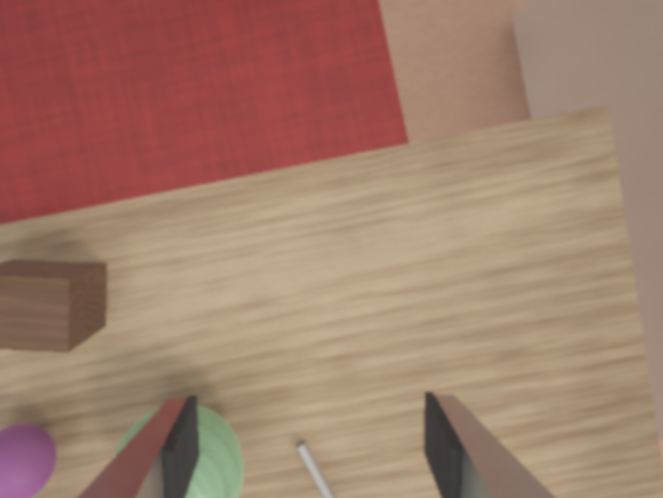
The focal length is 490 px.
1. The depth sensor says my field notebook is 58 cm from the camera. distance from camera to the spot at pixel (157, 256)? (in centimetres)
Looks like 27 cm.
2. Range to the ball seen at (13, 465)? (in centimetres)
Roughly 25 cm.
